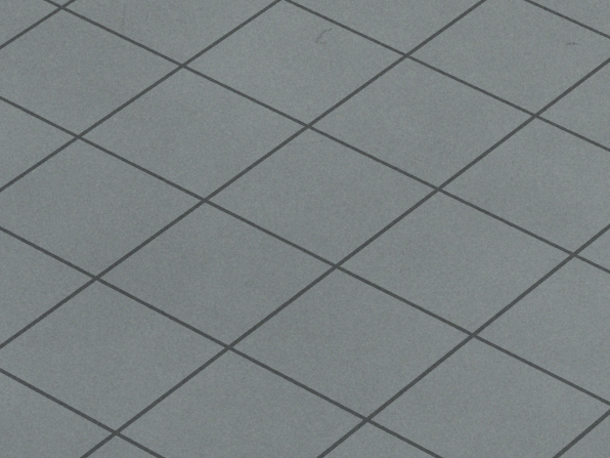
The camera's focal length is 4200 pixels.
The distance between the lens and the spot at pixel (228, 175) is 70.4 centimeters.
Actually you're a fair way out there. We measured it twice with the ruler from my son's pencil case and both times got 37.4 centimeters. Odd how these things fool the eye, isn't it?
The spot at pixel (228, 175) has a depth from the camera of 37.4 centimeters.
